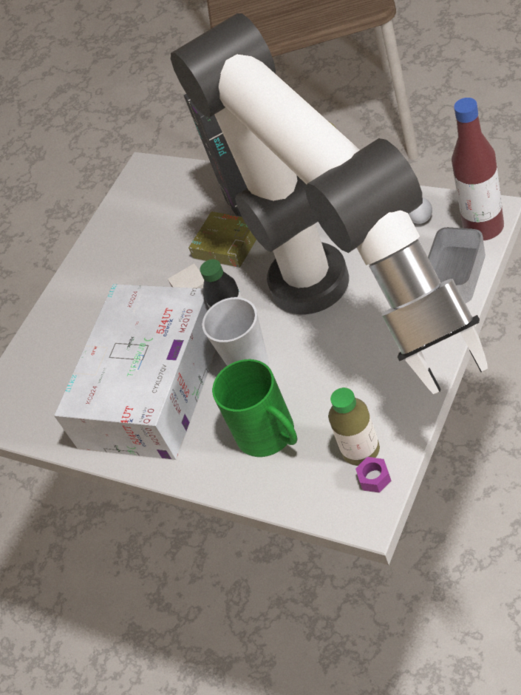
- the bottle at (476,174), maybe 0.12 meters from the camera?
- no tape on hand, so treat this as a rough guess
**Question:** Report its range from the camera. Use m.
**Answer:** 1.5 meters

